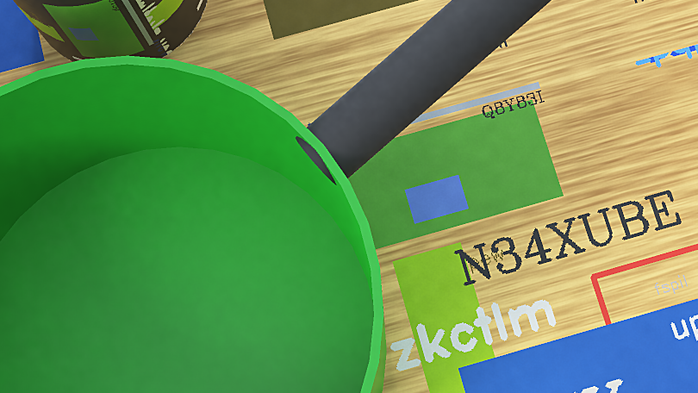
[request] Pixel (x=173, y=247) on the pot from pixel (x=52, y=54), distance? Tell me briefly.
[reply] Straight-line distance, pixel (x=173, y=247) on the pot to pixel (x=52, y=54): 97 millimetres.
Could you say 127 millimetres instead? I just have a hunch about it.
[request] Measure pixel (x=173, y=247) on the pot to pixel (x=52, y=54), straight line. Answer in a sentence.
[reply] A straight line from pixel (x=173, y=247) on the pot to pixel (x=52, y=54) would be 97 millimetres long.
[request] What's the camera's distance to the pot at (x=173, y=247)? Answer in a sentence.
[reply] The depth of the pot at (x=173, y=247) is 507 millimetres.
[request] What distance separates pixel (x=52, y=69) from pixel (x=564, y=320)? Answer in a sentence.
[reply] Going straight from pixel (x=52, y=69) to pixel (x=564, y=320) covers 211 millimetres.
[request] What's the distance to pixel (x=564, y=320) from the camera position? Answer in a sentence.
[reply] The depth at pixel (x=564, y=320) is 495 millimetres.
